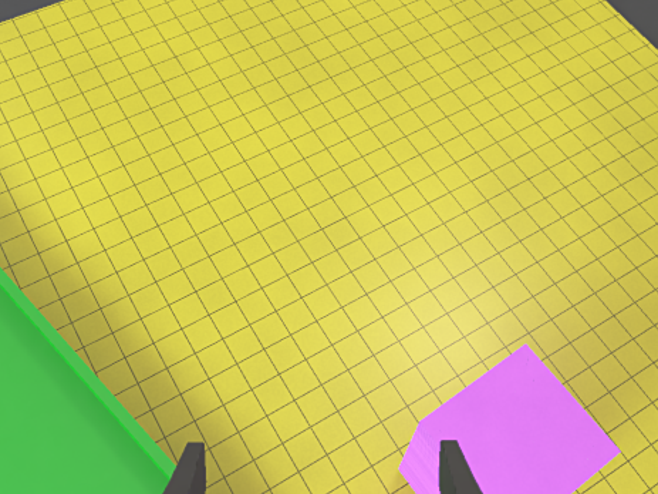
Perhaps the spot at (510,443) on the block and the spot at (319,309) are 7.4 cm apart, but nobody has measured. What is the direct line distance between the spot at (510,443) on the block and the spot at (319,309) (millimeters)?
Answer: 83 millimetres
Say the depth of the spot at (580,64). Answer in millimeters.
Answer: 311 millimetres
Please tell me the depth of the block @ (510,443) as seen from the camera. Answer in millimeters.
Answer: 190 millimetres
